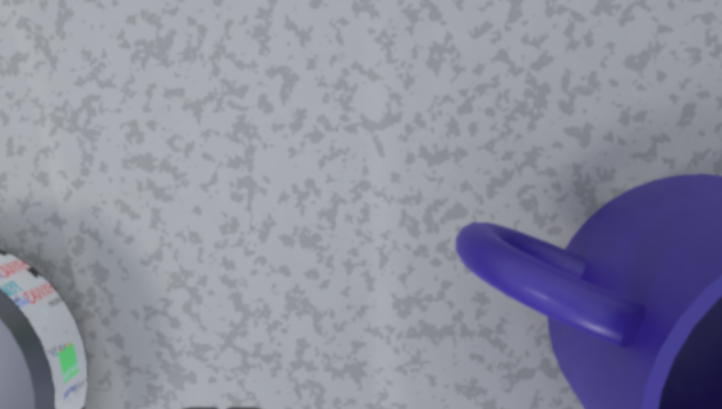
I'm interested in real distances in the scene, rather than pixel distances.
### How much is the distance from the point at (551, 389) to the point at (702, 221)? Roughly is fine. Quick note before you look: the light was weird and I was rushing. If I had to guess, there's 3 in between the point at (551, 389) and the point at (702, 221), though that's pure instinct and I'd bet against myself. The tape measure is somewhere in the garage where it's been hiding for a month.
Roughly 4 in in a straight line.

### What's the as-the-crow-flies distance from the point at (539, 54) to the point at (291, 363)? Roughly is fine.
The distance is about 5 in.

